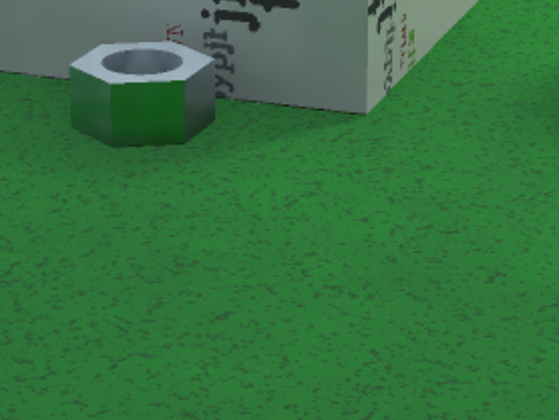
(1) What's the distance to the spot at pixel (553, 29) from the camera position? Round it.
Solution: about 0.69 metres
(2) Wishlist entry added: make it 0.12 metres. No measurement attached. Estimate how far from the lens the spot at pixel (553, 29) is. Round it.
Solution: about 0.69 metres
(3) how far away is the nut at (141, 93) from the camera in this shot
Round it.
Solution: about 0.59 metres
